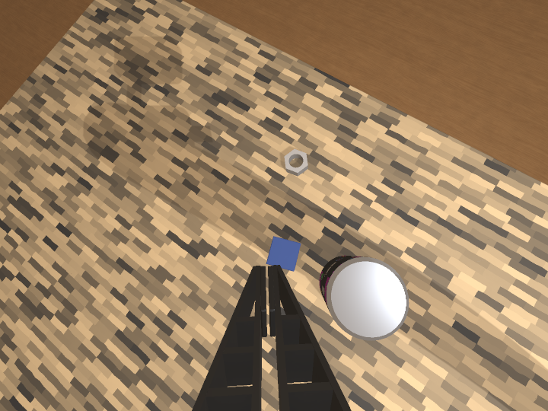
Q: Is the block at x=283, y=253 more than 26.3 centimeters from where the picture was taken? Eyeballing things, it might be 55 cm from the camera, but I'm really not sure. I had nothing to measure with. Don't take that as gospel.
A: yes
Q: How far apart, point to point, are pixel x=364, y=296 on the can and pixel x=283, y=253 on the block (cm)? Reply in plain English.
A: The distance from pixel x=364, y=296 on the can to pixel x=283, y=253 on the block is 11.5 centimeters.
